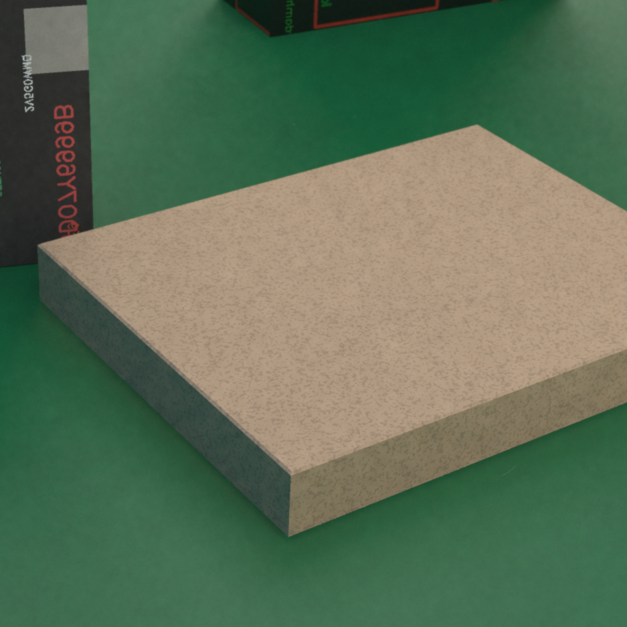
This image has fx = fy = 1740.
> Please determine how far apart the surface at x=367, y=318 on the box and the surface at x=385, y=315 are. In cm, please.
~0.6 cm
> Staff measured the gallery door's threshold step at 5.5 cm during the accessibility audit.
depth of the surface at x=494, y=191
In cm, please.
~65.5 cm
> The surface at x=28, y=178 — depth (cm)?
~62.3 cm
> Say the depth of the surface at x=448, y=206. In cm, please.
~64.3 cm
